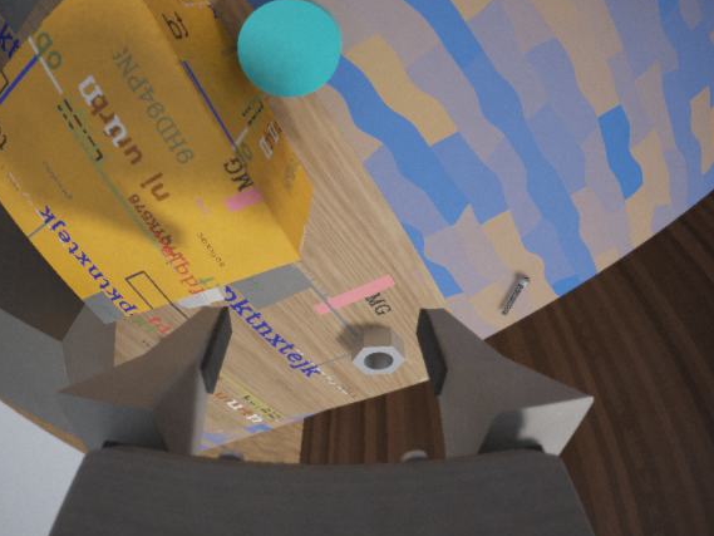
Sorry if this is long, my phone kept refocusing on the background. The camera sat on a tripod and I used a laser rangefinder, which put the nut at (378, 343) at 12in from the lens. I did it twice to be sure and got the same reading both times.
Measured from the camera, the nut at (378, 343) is 12in away.
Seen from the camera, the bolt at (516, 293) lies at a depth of 11.3in.
